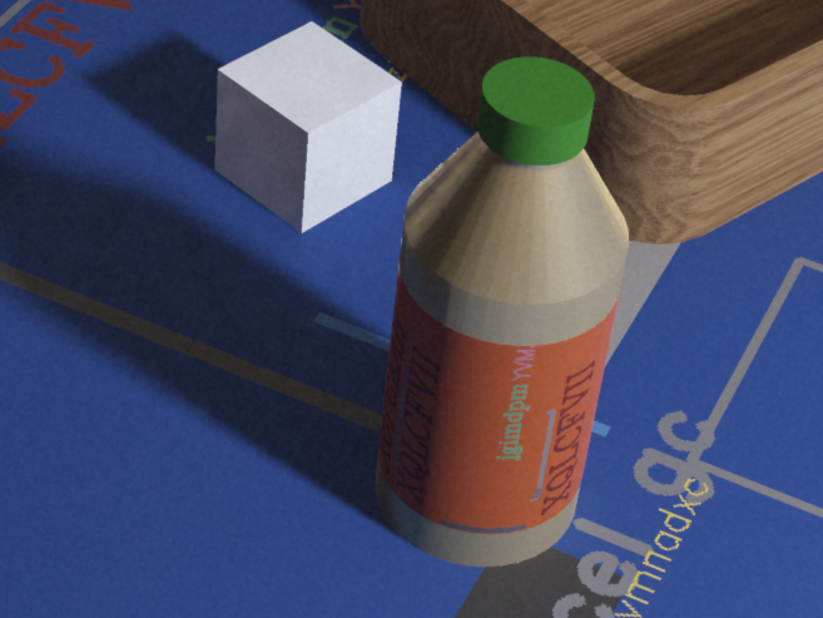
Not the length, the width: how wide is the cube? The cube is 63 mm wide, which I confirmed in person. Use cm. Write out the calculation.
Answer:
Real size = 6.3 cm (from the question)
No estimate is needed, so the answer is 6.3 cm.
